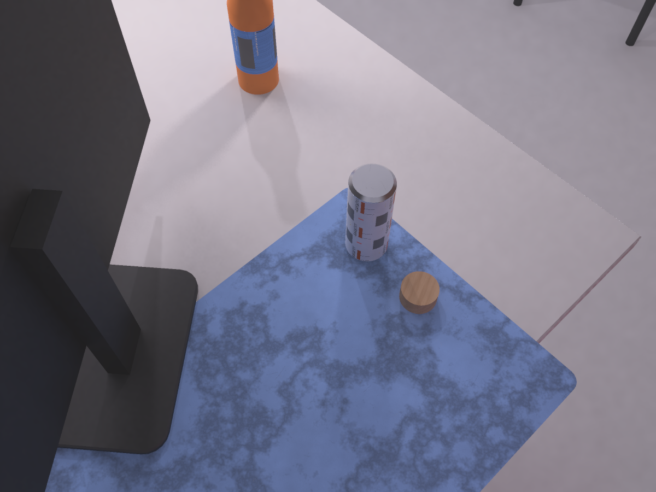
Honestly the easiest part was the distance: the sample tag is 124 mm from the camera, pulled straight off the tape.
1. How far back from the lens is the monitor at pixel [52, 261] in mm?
533 mm
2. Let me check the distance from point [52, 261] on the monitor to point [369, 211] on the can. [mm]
335 mm
